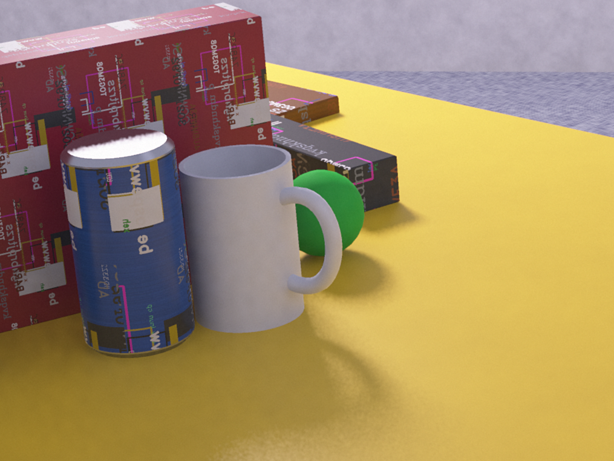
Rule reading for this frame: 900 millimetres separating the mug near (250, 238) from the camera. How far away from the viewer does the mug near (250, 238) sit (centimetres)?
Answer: 90 cm.
